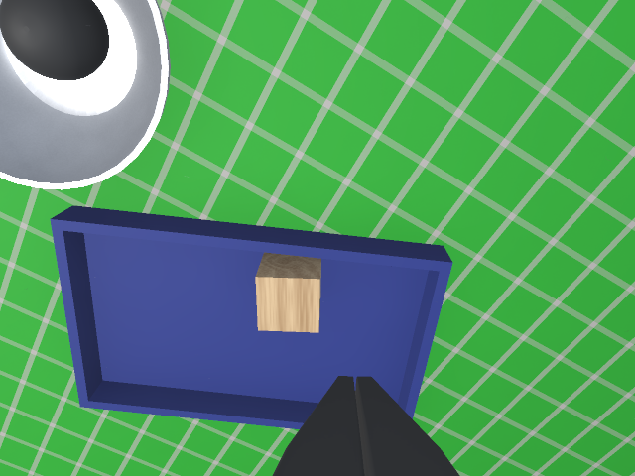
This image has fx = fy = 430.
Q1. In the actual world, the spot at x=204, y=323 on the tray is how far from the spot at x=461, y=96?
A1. about 209 millimetres

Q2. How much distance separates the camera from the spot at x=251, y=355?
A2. about 294 millimetres

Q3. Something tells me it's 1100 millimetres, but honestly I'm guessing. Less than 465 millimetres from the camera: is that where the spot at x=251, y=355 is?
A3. yes

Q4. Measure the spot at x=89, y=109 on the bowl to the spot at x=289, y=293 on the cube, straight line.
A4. about 146 millimetres

